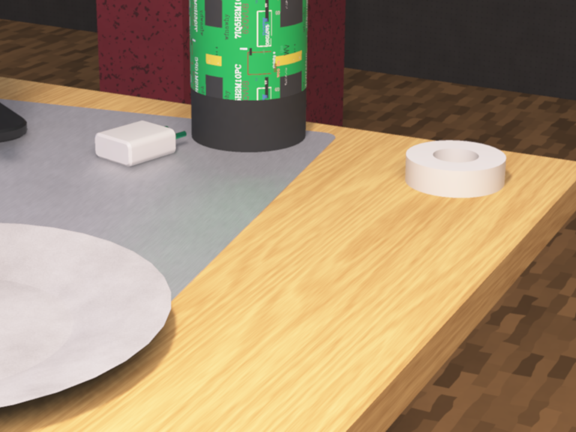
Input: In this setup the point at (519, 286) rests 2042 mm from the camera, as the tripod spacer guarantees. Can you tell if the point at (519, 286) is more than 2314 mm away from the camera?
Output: No.
